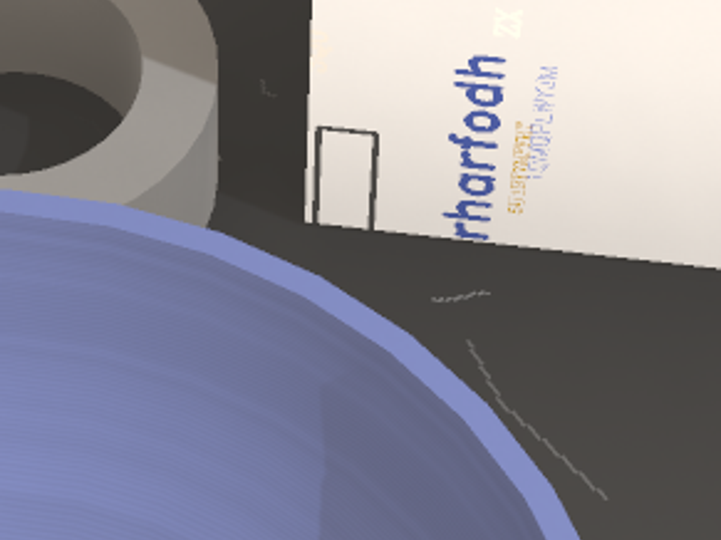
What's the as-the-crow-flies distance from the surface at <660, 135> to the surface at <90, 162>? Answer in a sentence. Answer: I'd say 6.3 centimetres.
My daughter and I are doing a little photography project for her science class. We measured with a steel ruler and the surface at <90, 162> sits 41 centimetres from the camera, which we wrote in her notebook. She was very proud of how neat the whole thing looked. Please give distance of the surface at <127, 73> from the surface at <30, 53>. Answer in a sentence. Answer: I get 1.5 centimetres.
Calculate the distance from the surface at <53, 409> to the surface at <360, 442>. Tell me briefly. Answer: Straight line: 3.4 centimetres.
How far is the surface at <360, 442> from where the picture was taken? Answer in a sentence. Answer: The camera is 37 centimetres from the surface at <360, 442>.
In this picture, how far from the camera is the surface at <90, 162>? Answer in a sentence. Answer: The answer is 41 centimetres.
